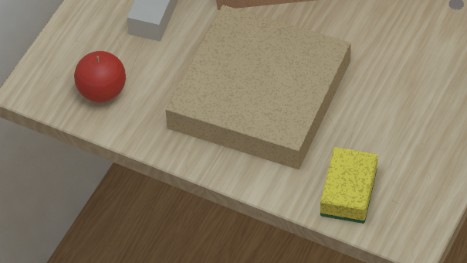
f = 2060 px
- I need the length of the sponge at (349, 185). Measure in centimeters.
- That's around 10 cm.
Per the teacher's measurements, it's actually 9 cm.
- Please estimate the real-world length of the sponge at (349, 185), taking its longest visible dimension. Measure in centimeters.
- 9 cm, going by the figure you gave.
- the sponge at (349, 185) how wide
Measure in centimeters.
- 6 cm wide.
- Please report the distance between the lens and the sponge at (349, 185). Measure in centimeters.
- 254 cm.
